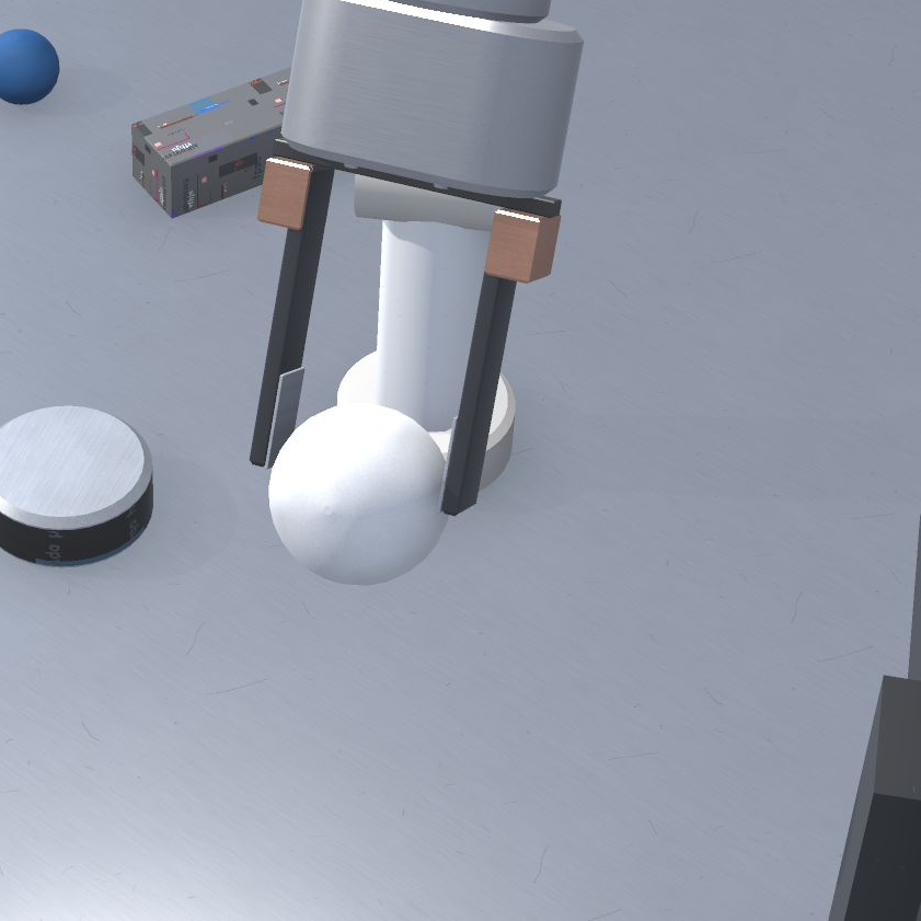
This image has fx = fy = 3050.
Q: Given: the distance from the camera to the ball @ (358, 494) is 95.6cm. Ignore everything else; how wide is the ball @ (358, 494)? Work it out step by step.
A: Depth ≈ 95.6 cm (given)
Edge pixels: (269, 499), (440, 489)
Apparent size = √((440 - 269)² + (499 - 489)²) = 171 px
Physical size = depth · apparent size / focal length = 95.6 · 171 / 3050 = 5.4 cm
